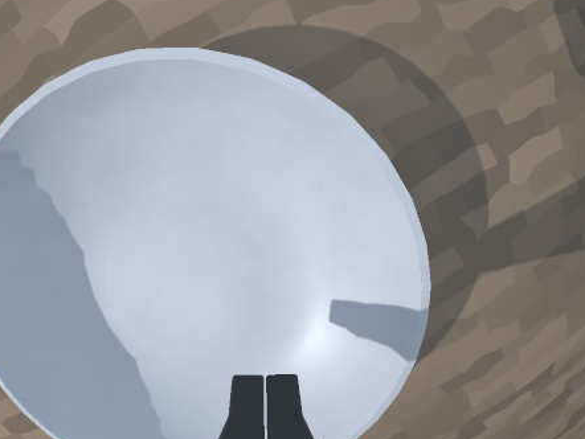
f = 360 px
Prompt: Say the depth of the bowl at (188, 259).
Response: Approx. 12.4 centimetres.

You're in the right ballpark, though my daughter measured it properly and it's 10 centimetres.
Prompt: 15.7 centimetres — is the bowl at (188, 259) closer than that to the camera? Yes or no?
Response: Yes.

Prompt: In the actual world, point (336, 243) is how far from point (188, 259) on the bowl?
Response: Approx. 4.3 centimetres.

